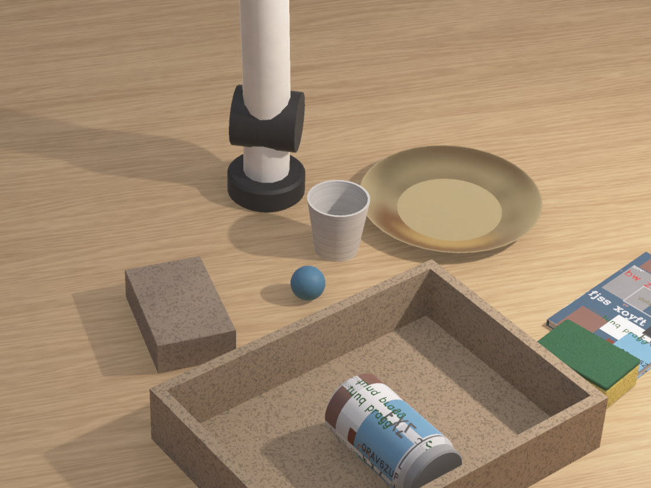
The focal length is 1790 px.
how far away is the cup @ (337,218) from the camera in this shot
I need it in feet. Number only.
7.2
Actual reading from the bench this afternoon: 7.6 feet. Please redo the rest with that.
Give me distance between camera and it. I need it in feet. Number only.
7.6
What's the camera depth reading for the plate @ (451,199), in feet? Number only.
8.2
